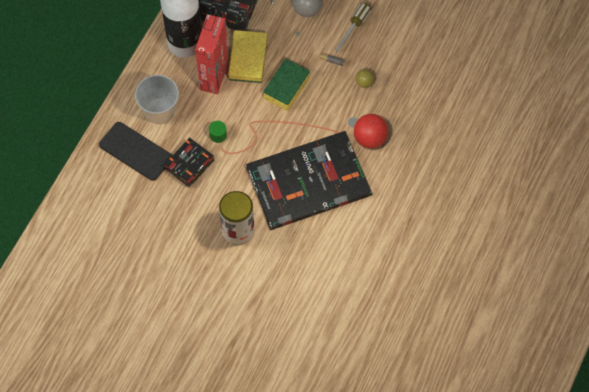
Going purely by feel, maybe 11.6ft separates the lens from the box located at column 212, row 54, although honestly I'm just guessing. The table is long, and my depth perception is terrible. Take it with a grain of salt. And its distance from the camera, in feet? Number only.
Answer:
9.2
